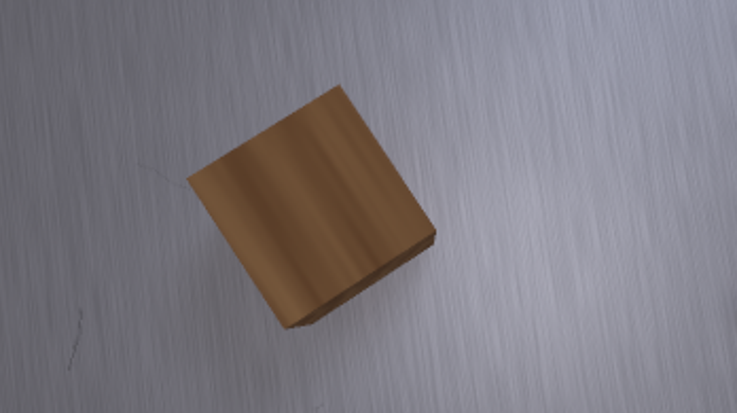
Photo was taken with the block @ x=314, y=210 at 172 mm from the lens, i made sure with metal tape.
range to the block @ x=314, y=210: 172 mm
